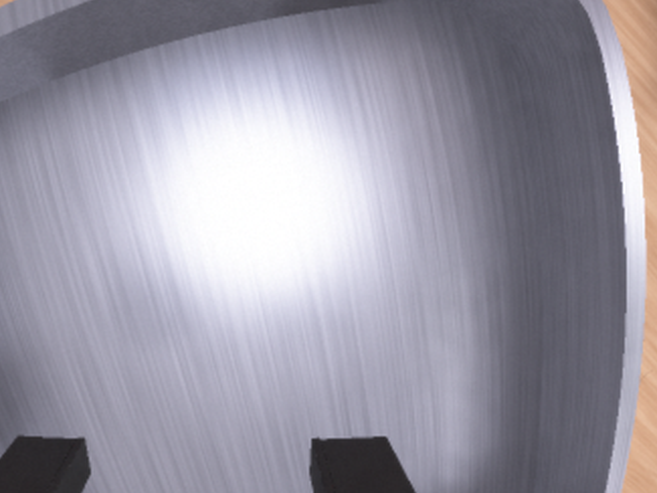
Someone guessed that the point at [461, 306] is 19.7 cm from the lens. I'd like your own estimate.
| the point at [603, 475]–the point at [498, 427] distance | 4.5 cm |
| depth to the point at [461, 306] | 14.7 cm |
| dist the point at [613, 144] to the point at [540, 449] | 11.2 cm |
